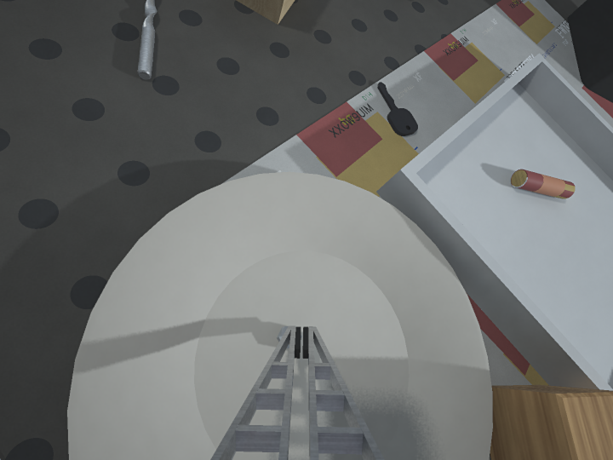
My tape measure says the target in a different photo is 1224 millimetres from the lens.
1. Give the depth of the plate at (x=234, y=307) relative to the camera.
149 millimetres.
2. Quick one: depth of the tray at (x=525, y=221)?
238 millimetres.
